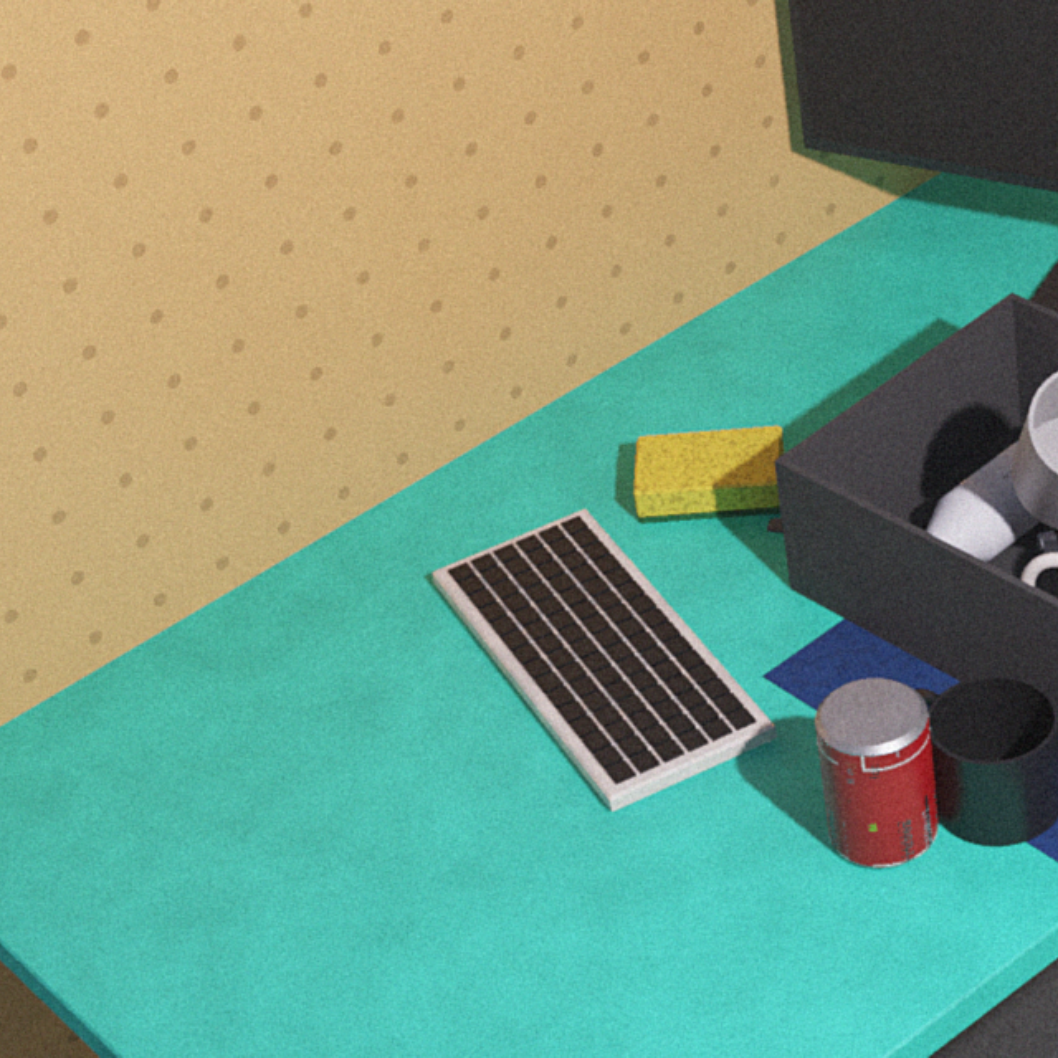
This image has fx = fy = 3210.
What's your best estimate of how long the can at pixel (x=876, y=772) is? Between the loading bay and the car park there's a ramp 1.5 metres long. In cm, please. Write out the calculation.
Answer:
Depth ≈ 211.5 cm
Endpoints: (867, 680), (889, 866)
Size in pixels = √((889 - 867)² + (866 - 680)²) = 187 px
True size = depth · size in pixels / focal length = 211.5 · 187 / 3210 = 12.3 cm
